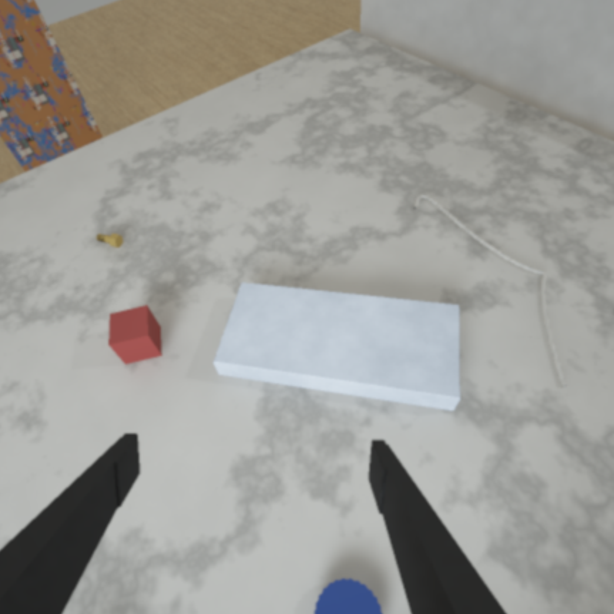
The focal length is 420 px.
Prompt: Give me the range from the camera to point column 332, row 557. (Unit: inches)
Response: 11.9

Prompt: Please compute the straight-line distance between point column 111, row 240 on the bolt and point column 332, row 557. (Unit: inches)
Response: 16.8

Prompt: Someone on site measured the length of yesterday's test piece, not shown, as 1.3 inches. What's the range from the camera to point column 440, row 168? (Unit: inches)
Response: 22.2

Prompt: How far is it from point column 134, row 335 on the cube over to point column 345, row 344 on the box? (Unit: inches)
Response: 7.9

